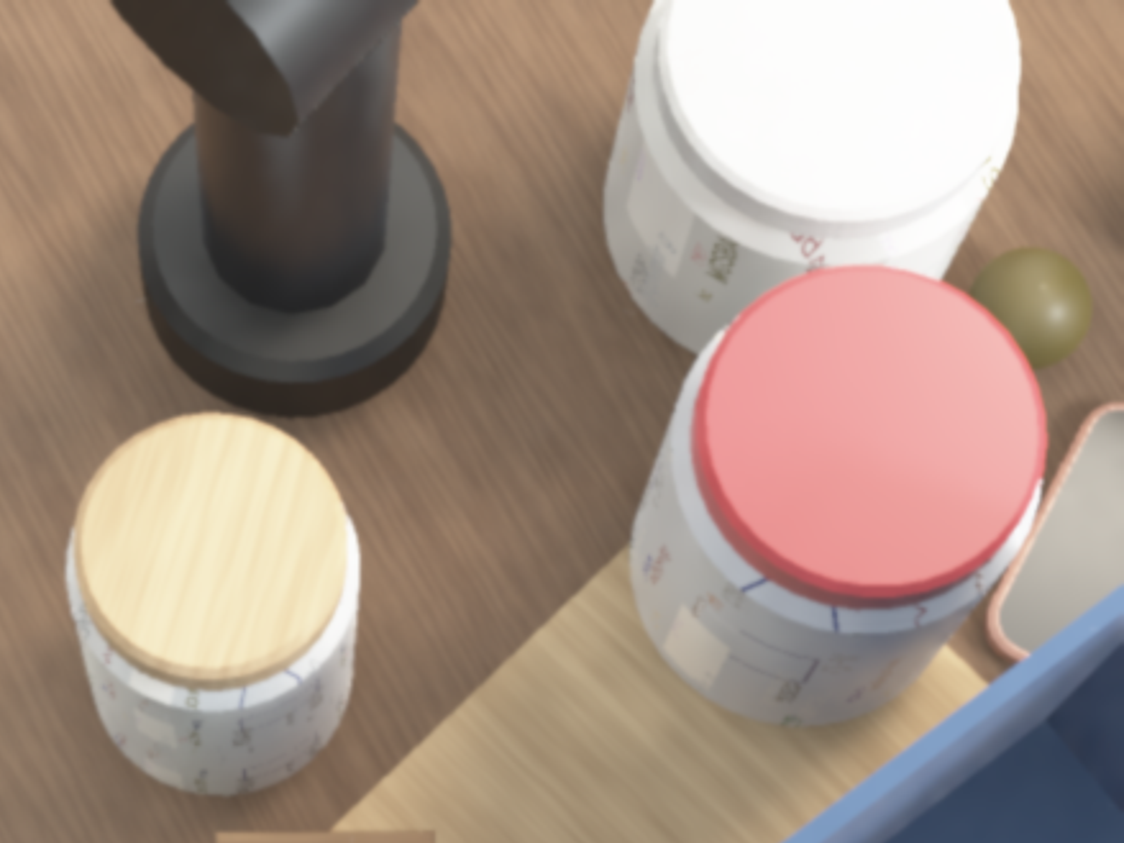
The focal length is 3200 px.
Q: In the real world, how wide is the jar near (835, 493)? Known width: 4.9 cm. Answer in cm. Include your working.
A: Physical size = 4.9 cm (given)
There's nothing to calculate: the width is 4.9 cm.
